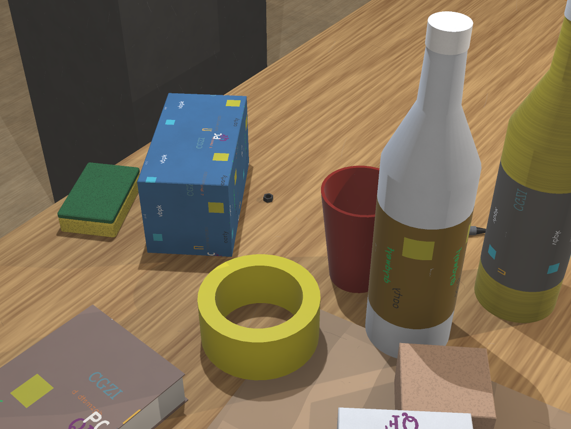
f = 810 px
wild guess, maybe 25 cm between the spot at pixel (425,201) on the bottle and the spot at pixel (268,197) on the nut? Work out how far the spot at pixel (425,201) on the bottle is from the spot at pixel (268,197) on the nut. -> 31 cm
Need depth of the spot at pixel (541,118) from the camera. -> 62 cm
